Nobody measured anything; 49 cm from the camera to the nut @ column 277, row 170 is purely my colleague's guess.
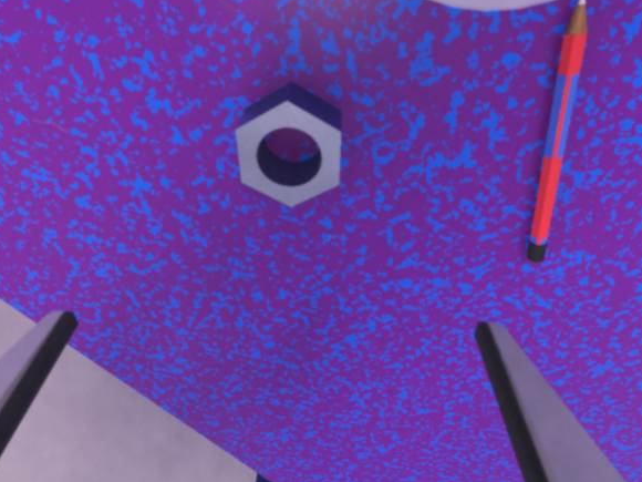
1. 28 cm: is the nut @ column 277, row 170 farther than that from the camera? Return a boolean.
False
